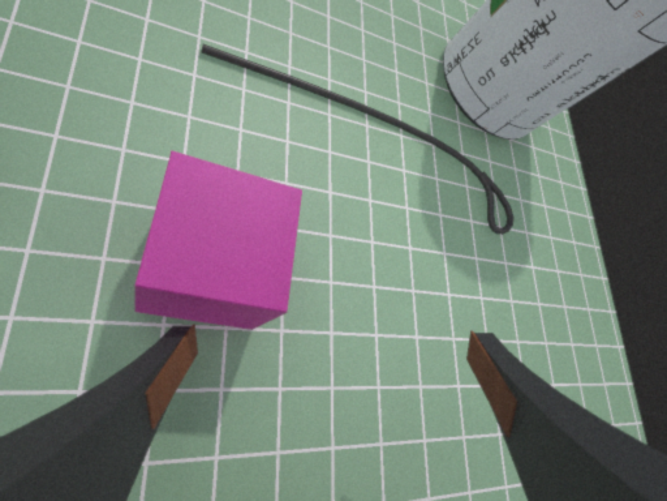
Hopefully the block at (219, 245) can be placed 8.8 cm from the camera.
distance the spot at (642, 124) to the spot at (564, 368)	44.7 cm
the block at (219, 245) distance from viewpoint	10.8 cm
